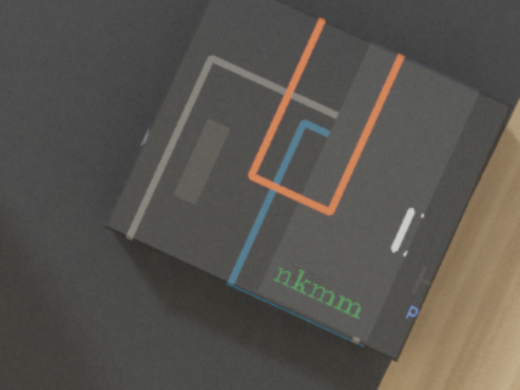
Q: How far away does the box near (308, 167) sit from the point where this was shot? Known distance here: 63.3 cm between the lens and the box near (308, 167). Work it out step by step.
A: Depth = 63.3 cm (your figure)
So the depth is 63.3 cm.
